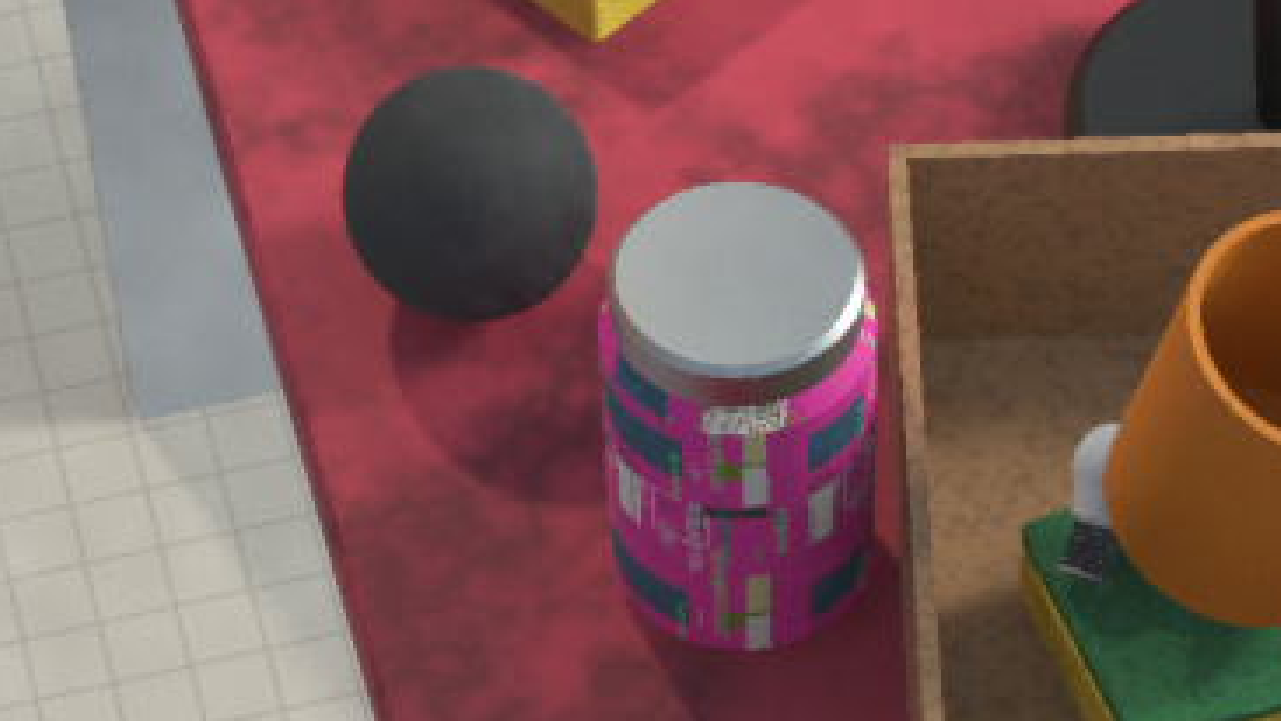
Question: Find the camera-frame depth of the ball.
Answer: 1.32 meters.

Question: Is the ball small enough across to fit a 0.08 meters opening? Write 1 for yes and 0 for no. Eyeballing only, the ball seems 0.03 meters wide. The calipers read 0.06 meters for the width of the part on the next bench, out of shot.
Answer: 1.

